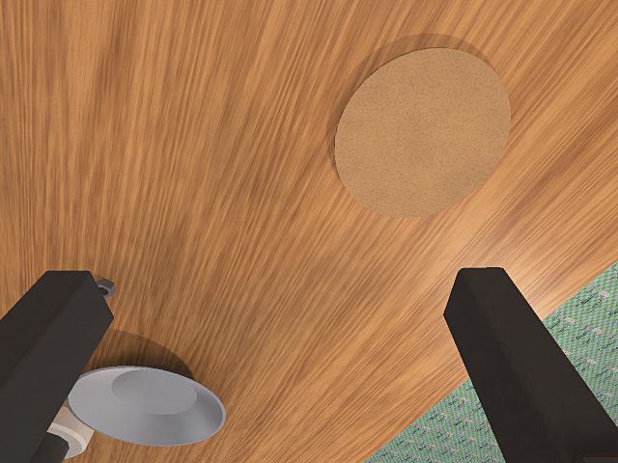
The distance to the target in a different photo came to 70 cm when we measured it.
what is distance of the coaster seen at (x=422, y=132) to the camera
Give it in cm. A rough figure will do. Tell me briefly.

Depth: 19 cm.

